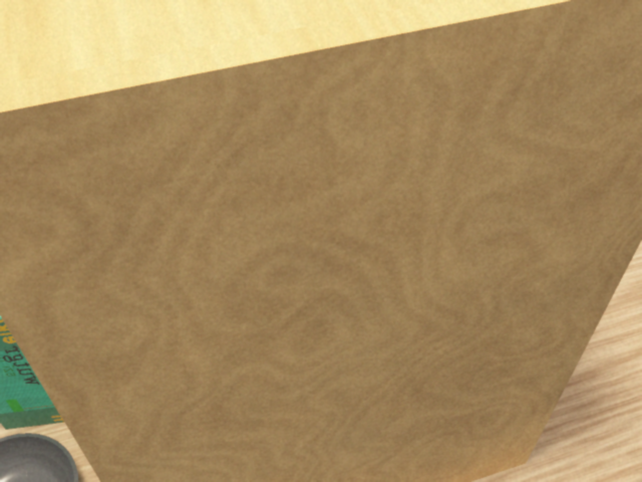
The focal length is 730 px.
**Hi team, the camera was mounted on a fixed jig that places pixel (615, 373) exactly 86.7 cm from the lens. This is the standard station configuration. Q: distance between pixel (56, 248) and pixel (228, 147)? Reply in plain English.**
I get 9.4 cm.

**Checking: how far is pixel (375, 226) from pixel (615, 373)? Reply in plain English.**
59 cm

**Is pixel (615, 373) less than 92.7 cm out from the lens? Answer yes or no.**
yes

